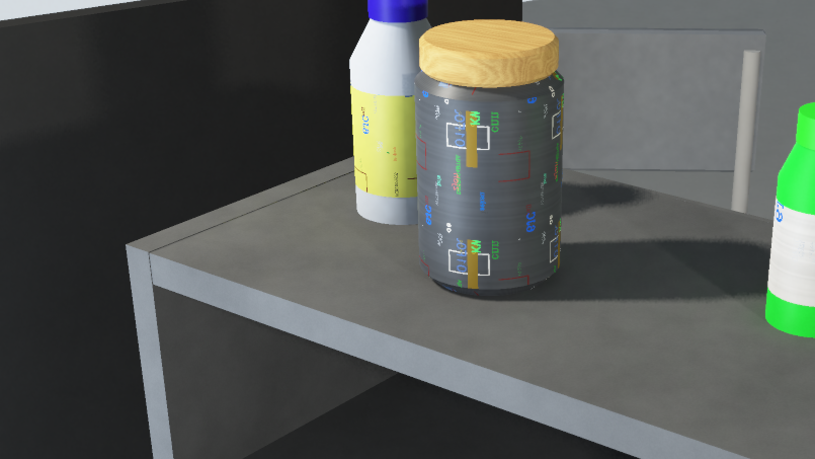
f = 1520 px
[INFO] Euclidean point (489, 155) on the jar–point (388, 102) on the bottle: 0.11m
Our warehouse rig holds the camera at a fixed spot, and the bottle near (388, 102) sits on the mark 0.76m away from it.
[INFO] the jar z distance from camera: 0.67m
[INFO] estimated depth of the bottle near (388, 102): 0.76m
